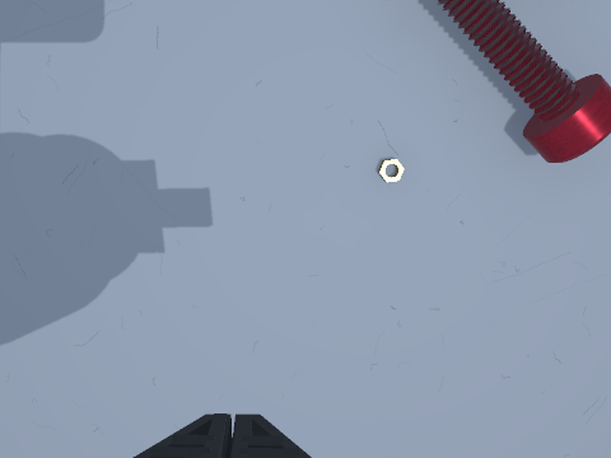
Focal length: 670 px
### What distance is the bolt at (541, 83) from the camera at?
~27.7cm

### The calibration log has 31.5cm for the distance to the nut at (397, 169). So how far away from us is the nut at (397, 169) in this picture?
31.5cm

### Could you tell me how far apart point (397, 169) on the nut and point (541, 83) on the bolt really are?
~7.2cm

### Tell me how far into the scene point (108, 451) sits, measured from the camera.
~32.4cm

